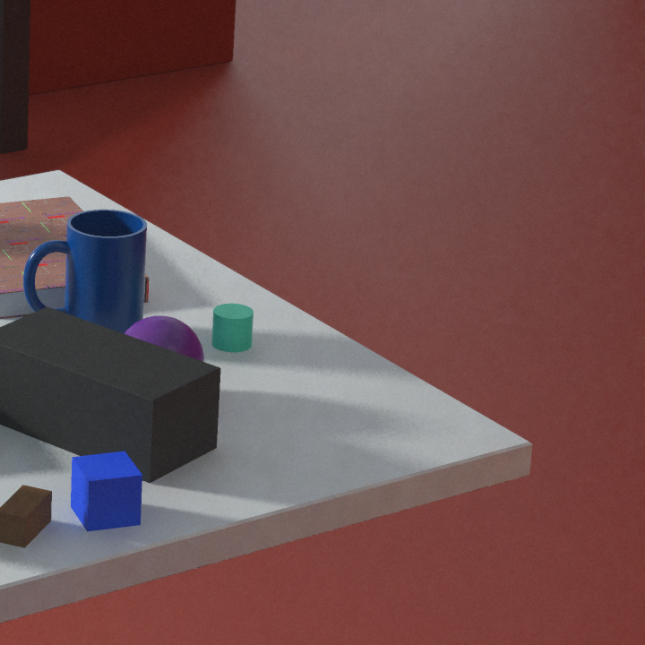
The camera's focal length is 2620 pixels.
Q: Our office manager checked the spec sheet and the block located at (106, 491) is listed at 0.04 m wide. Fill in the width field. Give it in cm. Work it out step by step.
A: Actual span = 4.0 cm (given)
Answer: 4.0 cm
